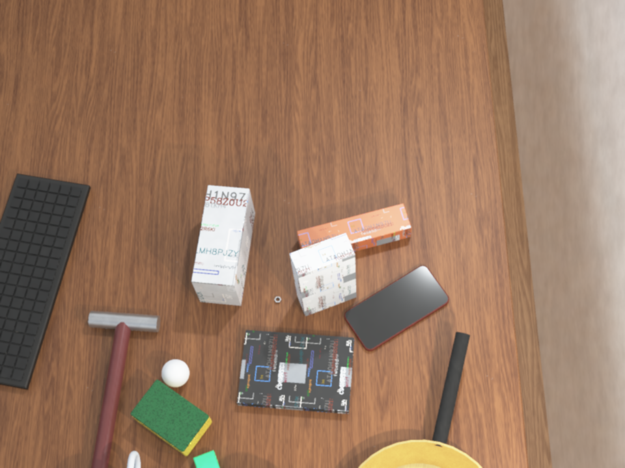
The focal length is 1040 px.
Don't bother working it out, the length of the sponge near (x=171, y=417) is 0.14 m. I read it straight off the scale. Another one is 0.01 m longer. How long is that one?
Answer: 0.15 m
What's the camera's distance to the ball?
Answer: 2.08 m
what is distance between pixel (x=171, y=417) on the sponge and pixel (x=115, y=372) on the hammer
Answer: 0.16 m
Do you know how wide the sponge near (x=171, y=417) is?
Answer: 0.09 m
